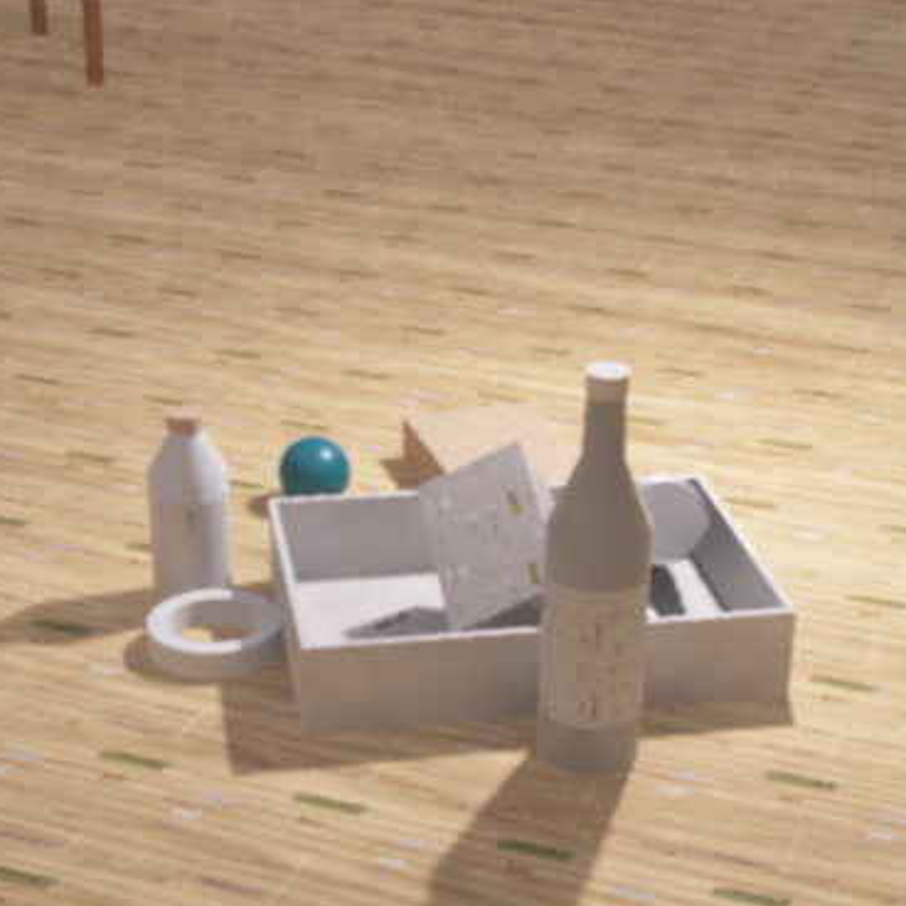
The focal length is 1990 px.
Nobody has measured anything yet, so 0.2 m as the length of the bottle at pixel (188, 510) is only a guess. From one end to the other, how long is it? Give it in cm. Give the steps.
Distance from the camera ≈ 160.1 cm
Endpoints: (184, 404), (192, 589)
Span in pixels = √((192 - 184)² + (589 - 404)²) = 185 px
True span = distance from the camera · span in pixels / focal length = 160.1 · 185 / 1990 = 14.9 cm
